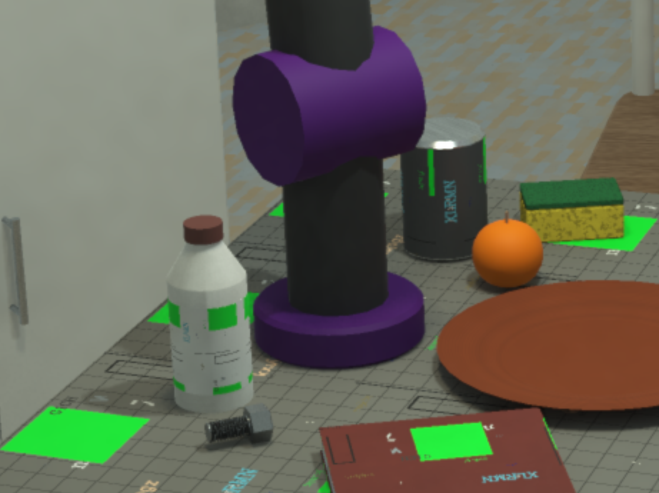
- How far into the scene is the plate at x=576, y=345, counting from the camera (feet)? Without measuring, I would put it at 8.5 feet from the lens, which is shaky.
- 7.5 feet or so.
